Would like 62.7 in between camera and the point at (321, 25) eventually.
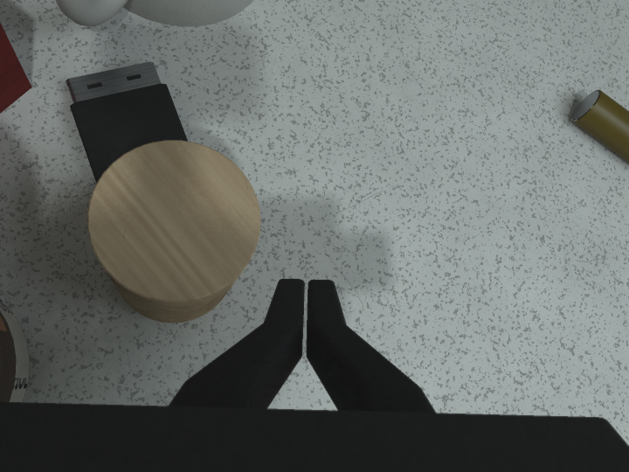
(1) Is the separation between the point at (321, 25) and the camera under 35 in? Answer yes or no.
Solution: Yes
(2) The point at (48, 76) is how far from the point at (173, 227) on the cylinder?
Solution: Approx. 4.3 in
